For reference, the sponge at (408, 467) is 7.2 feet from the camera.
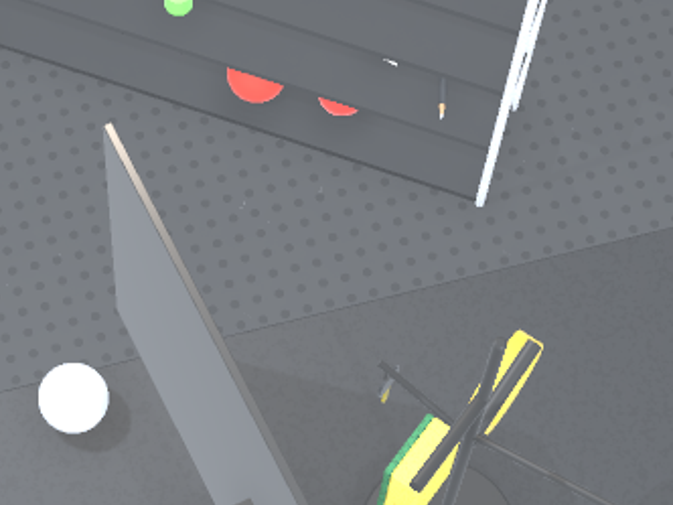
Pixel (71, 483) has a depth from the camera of 8.6 feet.
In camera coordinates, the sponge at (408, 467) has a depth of 7.2 feet.
